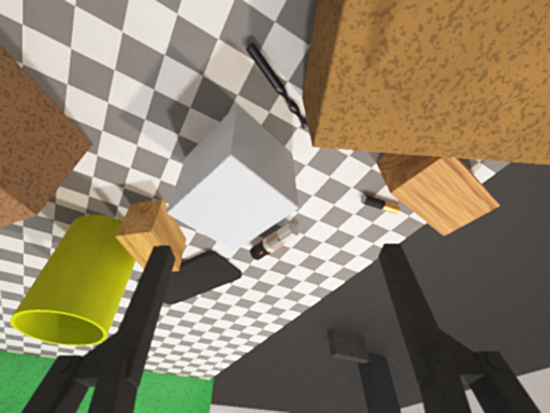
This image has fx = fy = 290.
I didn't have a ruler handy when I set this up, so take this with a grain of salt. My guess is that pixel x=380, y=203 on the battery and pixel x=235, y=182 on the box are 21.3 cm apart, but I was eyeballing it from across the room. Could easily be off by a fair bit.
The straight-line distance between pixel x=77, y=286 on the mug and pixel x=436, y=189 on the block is 32.5 cm.
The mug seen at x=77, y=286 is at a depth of 25.9 cm.
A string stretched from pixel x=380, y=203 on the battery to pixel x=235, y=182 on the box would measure 17.4 cm.
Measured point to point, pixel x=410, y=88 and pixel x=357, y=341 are 266.6 cm apart.
